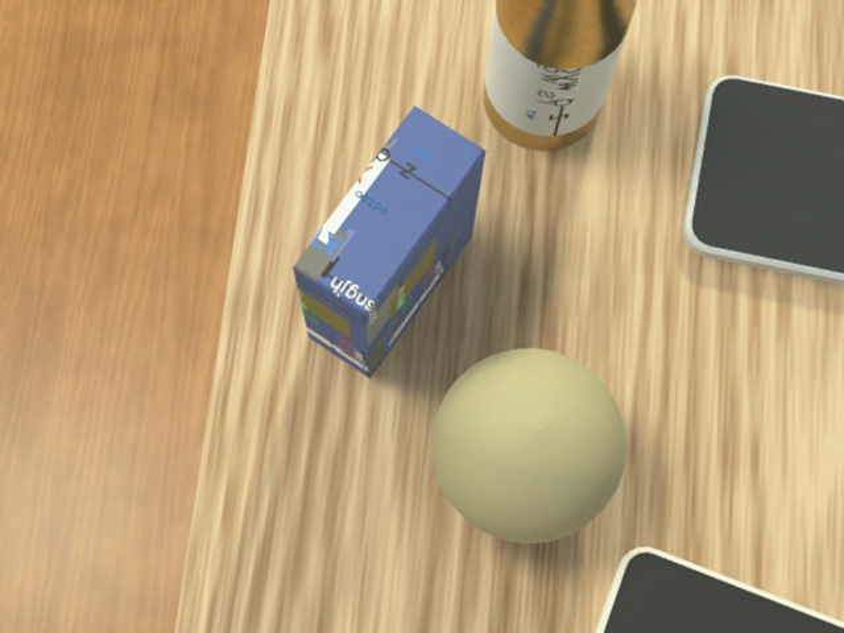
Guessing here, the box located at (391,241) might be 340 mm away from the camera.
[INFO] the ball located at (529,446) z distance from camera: 436 mm
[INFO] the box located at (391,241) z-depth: 434 mm
